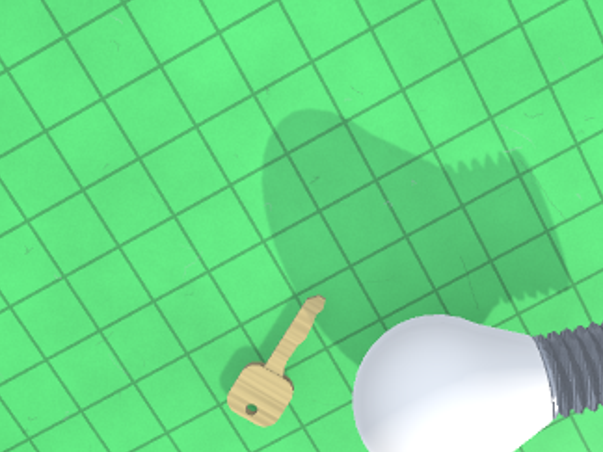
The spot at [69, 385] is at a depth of 227 millimeters.
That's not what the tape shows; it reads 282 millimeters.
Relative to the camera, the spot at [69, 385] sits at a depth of 282 millimeters.
